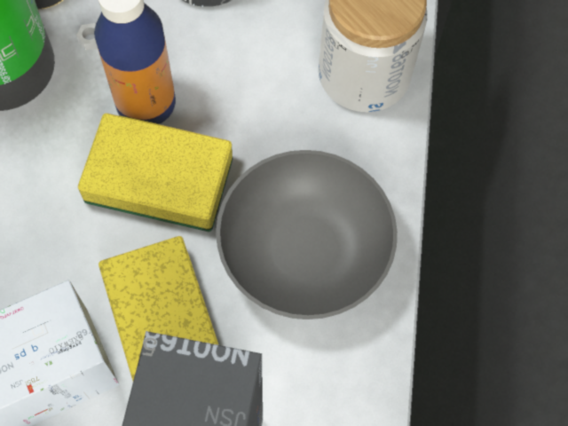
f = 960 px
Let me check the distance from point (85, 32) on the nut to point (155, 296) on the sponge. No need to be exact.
25 cm

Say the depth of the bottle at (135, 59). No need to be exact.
69 cm

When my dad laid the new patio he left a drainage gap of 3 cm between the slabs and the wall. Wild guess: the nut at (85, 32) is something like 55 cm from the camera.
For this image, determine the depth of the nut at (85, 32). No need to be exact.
82 cm

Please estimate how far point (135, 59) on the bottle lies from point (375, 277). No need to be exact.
24 cm

